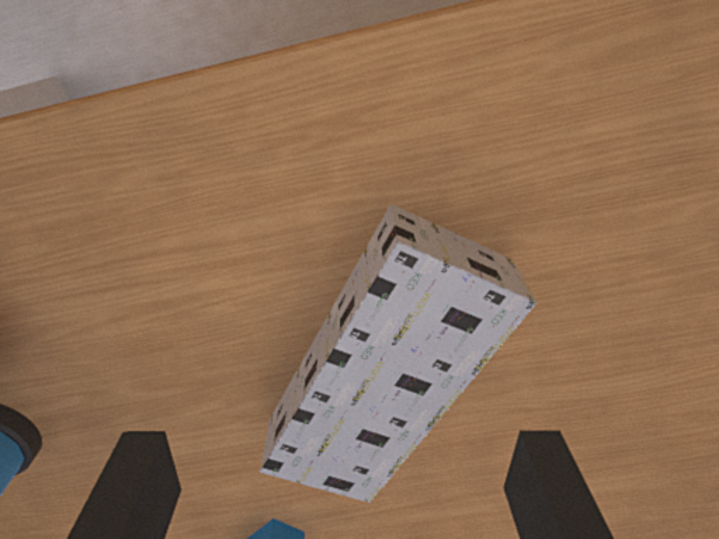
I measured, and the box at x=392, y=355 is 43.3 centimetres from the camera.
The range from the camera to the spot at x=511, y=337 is 52.6 centimetres.
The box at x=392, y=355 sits 43.3 centimetres from the camera.
